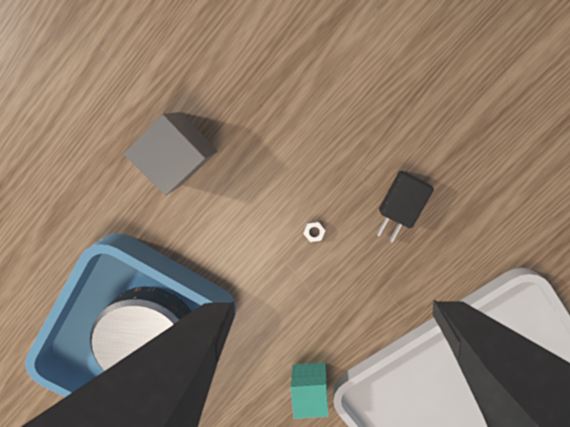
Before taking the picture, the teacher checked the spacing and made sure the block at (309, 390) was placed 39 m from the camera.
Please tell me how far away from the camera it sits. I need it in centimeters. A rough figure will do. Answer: 39 m can't be right. It looks like about 39 centimeters.
